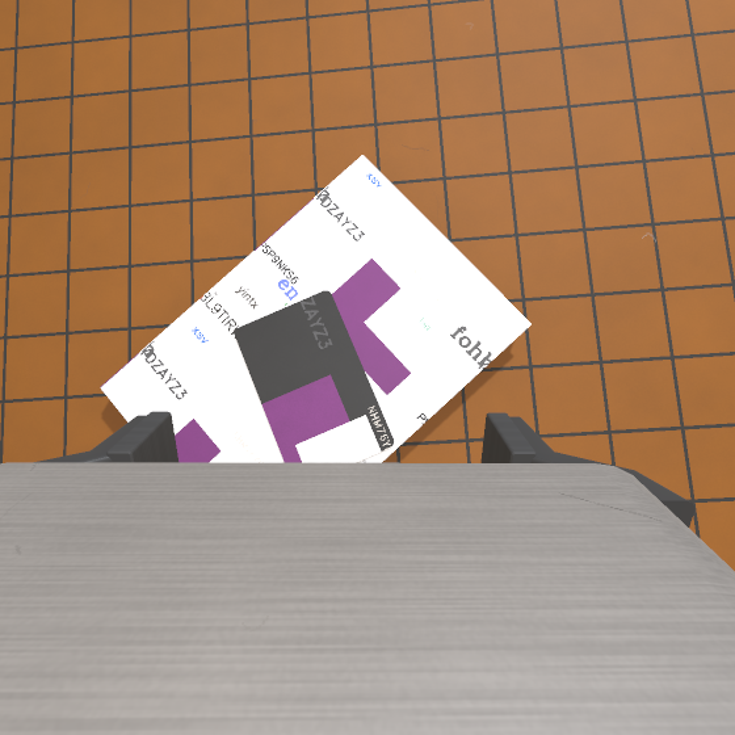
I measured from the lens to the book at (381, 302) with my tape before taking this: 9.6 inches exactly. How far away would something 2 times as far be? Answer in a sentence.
That comes to 19.2 inches.
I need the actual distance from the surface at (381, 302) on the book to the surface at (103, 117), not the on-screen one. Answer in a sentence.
I get 9.1 inches.
